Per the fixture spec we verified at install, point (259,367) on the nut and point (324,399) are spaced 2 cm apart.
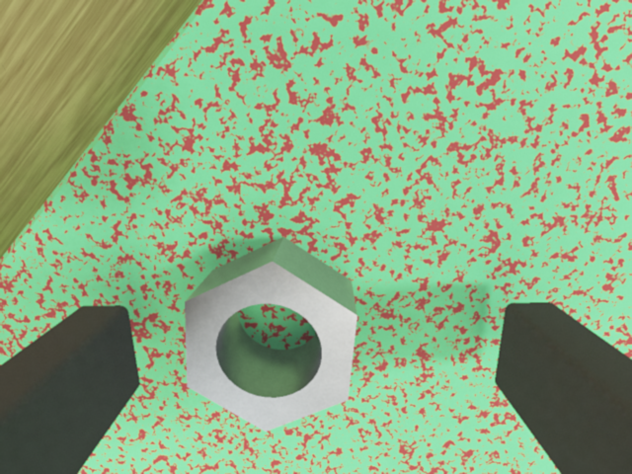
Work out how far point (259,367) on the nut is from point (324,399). 2 cm
